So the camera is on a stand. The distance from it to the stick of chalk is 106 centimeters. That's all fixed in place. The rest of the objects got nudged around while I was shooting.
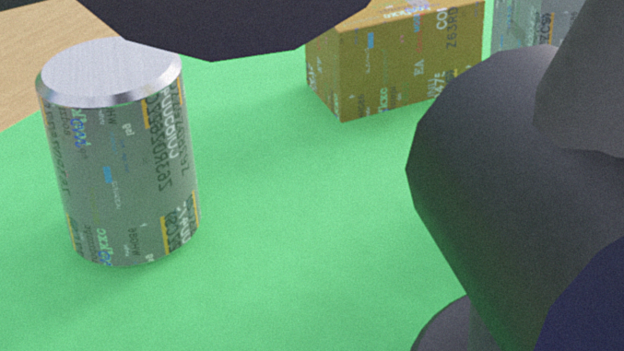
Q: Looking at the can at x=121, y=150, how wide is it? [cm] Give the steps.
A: Distance: about 43.9 cm
Endpoints: (52, 161), (191, 142)
Apparent size = sqrt((191 - 52)^2 + (161 - 142)^2) = 140 px
Focal length: about 830 px
Real size = distance * apparent size / focal length = 43.9 * 140 / 830 = 7.4 cm
